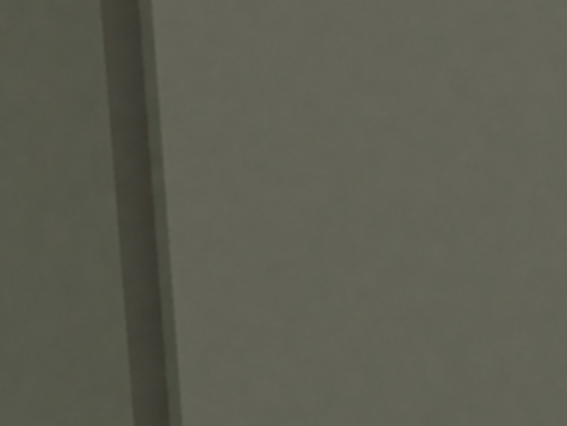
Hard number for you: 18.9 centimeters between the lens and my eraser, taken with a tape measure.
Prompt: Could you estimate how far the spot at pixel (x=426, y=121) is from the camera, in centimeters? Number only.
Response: 26.1

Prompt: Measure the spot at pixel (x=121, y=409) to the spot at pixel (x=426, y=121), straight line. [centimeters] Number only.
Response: 4.1

